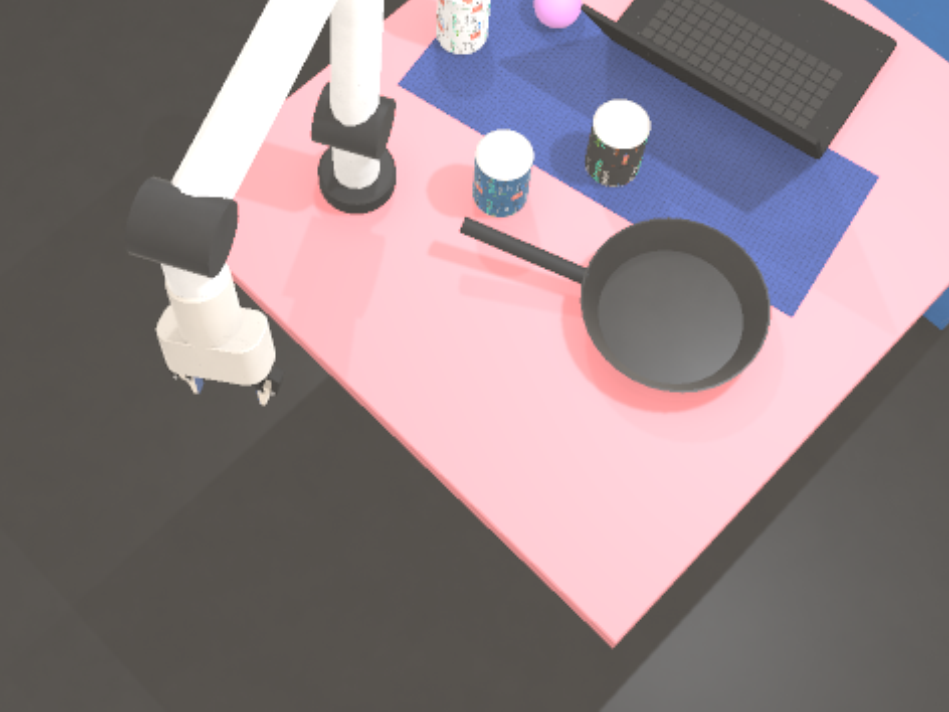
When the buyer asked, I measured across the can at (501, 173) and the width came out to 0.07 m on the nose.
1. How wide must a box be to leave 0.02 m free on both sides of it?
0.11 m
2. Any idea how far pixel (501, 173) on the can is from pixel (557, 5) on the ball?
approximately 0.32 m
